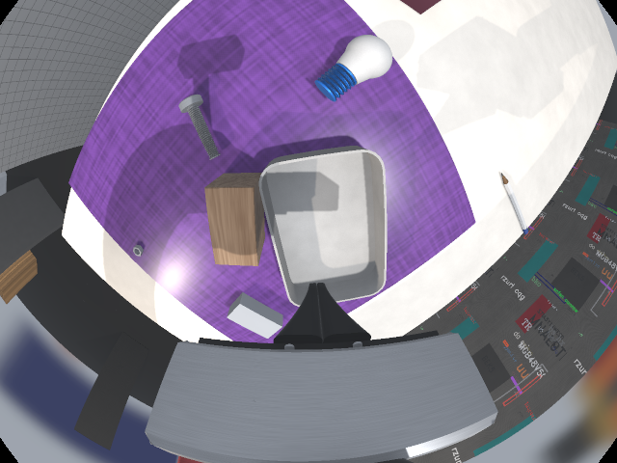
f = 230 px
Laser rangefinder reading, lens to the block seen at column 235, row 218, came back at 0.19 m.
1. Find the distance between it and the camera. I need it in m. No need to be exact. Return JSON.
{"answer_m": 0.19}
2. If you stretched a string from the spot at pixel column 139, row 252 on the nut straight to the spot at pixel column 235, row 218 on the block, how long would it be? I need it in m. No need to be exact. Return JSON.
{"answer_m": 0.2}
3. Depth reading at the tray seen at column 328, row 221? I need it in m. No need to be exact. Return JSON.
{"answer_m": 0.26}
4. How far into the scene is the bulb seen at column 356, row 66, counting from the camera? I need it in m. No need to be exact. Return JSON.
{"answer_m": 0.16}
